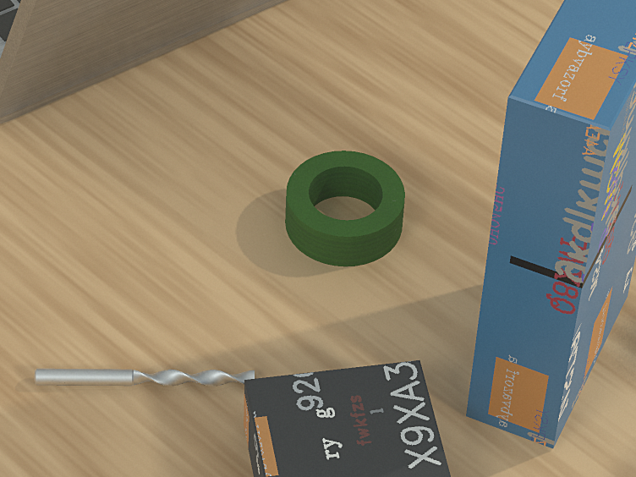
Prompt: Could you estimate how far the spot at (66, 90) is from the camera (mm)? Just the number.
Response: 1060

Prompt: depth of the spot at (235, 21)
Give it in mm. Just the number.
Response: 1100

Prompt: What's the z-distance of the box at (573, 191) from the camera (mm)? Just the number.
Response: 833

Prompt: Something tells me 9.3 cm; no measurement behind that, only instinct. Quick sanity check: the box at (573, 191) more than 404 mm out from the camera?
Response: yes

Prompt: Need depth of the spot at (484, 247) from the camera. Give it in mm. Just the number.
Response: 1011

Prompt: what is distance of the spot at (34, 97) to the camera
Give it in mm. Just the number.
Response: 1045

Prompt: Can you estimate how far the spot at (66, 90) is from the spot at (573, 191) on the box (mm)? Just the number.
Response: 311

